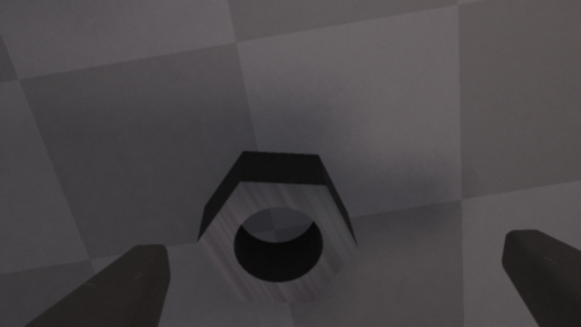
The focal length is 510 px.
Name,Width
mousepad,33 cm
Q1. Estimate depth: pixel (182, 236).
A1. roughly 13 cm

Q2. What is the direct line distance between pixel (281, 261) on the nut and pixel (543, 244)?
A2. roughly 6 cm

